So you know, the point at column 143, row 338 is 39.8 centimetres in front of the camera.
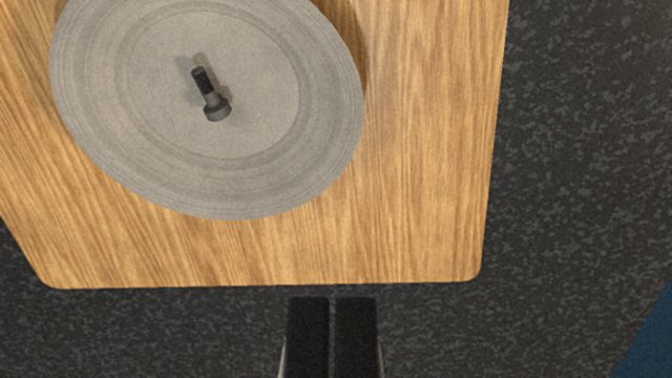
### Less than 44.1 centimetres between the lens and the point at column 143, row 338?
Yes

